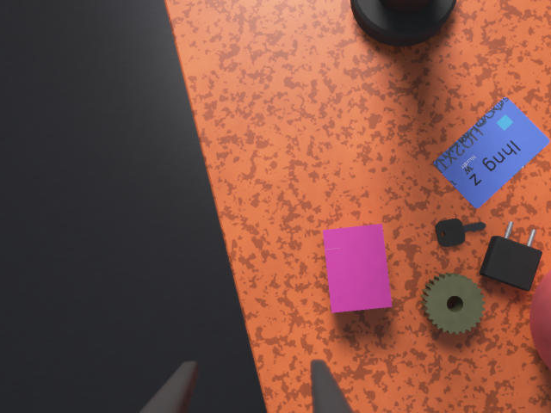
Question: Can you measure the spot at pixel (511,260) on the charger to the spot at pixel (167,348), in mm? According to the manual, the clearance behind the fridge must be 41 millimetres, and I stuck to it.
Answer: 1006 millimetres

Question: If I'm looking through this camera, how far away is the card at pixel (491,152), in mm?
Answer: 389 millimetres

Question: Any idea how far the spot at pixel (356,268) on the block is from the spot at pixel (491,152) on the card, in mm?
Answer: 155 millimetres

